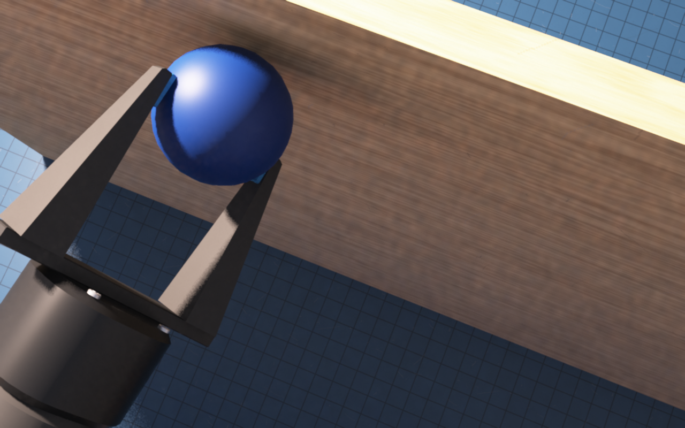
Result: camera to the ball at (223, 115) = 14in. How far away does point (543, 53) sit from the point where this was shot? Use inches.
12.7in from the camera.
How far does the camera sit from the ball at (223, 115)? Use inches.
From what you told me, 14in.
